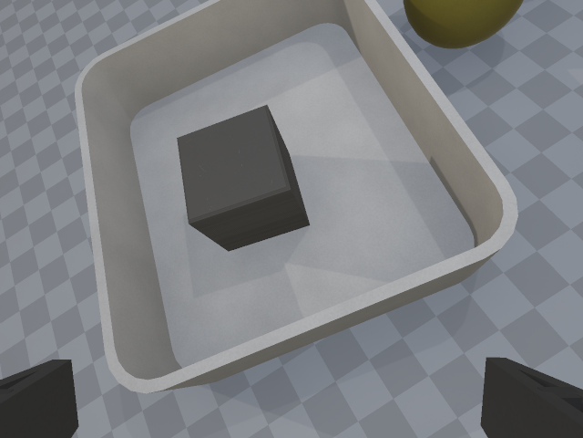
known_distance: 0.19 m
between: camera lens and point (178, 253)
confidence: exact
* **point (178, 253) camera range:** 0.19 m
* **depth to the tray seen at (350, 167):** 0.18 m
